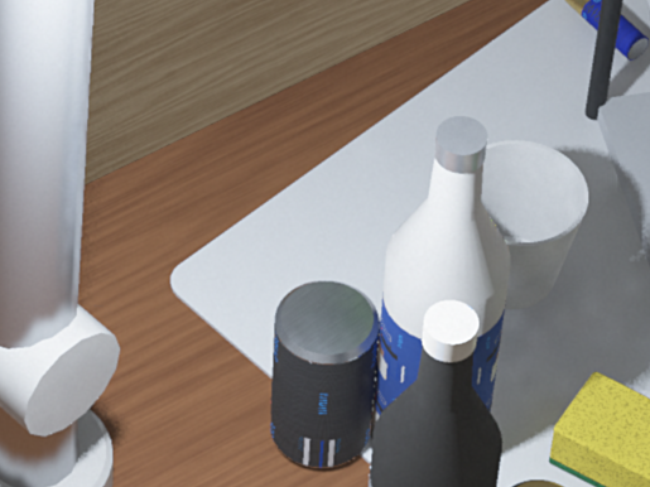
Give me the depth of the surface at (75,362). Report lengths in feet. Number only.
6.3
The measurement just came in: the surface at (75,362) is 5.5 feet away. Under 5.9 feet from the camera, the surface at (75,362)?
Yes.
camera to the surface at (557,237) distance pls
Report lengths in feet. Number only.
6
